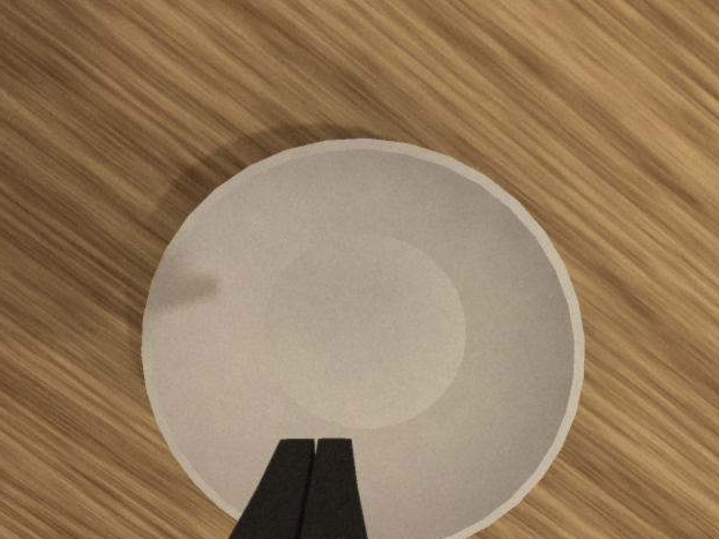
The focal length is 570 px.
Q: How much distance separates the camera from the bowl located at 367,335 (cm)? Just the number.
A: 20.2
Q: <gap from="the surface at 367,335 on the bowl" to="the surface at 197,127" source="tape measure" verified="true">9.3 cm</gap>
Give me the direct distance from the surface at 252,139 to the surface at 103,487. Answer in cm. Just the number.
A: 14.9
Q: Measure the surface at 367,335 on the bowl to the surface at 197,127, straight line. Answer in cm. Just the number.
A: 9.3
